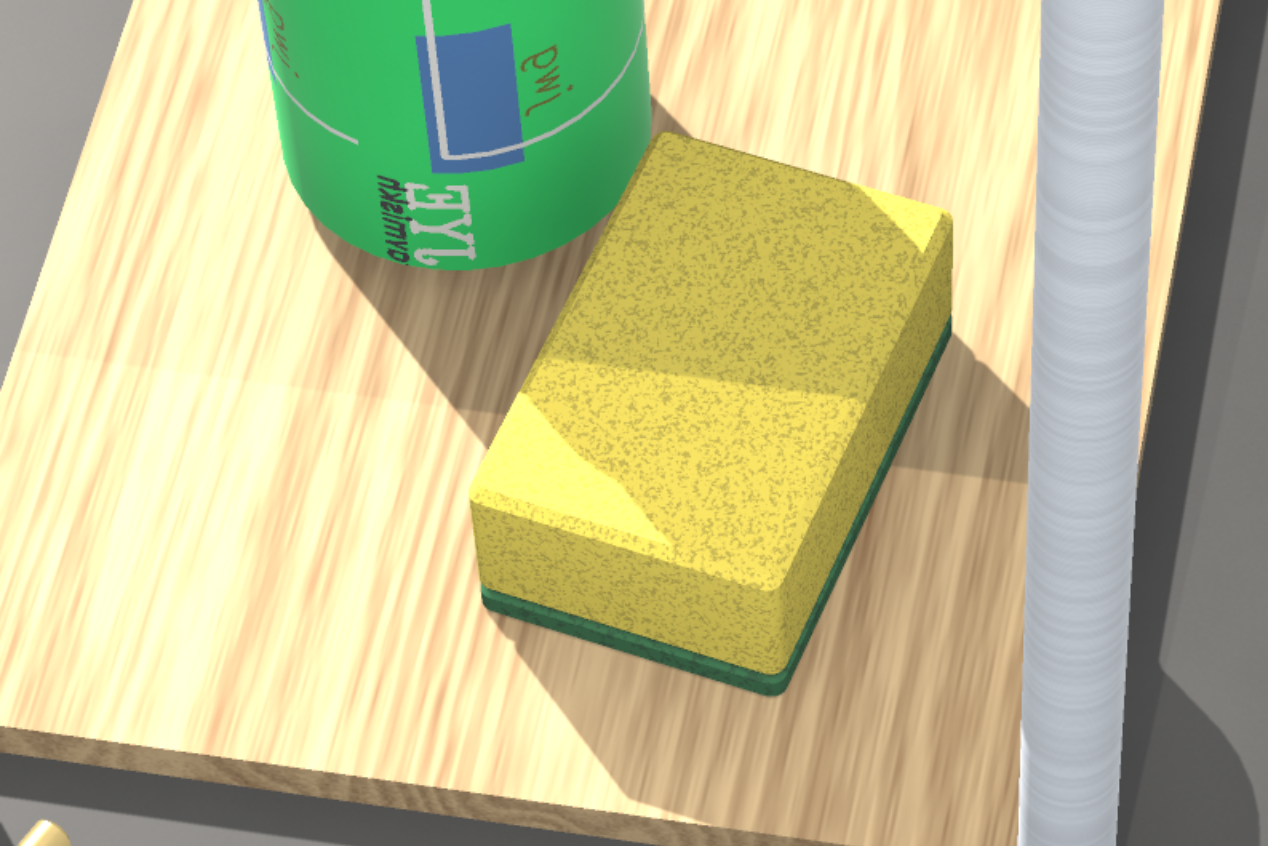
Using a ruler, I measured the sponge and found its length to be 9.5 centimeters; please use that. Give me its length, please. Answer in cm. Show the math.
Actual size ≈ 9.5 cm (your figure)
There's nothing to calculate: the length is 9.5 cm.
